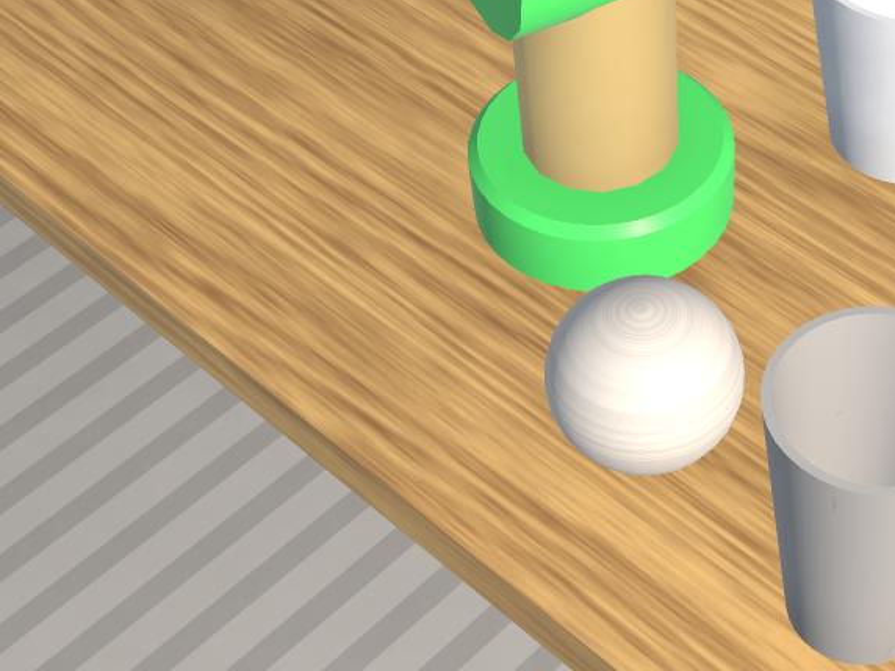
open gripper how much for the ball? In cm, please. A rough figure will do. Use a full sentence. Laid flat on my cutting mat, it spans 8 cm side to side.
The true width of the ball is 8 cm.

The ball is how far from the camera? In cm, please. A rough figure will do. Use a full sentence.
Seen from the camera, the ball lies at a depth of 74 cm.

